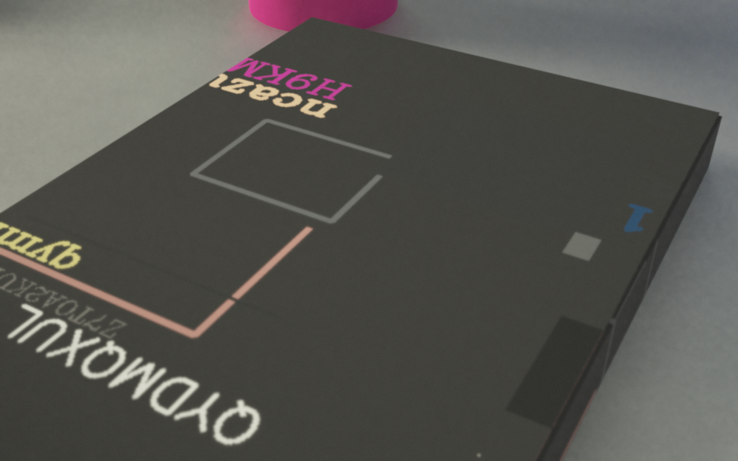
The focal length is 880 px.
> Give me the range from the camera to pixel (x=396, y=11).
14.4 inches
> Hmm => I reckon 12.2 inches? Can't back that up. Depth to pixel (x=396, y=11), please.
14.4 inches
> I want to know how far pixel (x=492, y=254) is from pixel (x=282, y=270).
1.9 inches
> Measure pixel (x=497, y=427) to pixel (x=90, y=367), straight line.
3.1 inches
